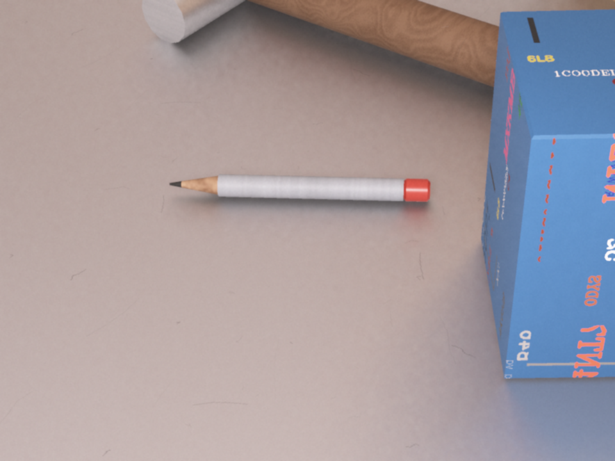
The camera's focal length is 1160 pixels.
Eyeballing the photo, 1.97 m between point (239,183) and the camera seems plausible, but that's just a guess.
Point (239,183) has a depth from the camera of 0.44 m.
